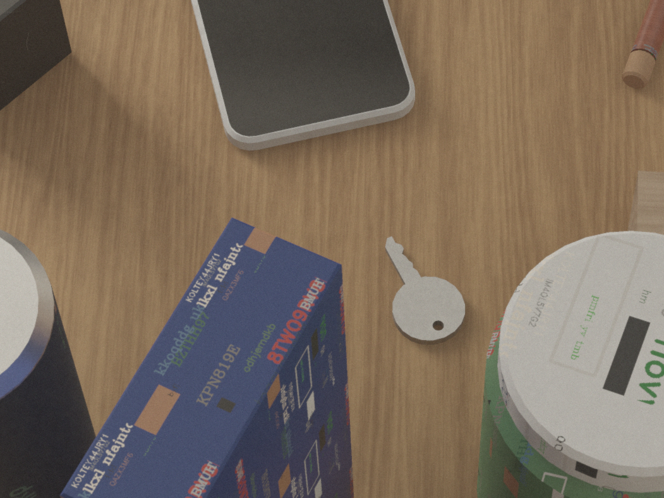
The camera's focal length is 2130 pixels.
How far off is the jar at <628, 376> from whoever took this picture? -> The range from the camera to the jar at <628, 376> is 615 millimeters.
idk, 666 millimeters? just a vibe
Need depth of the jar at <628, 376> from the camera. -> In camera coordinates, the jar at <628, 376> has a depth of 615 millimeters.
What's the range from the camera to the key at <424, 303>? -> In camera coordinates, the key at <424, 303> has a depth of 750 millimeters.
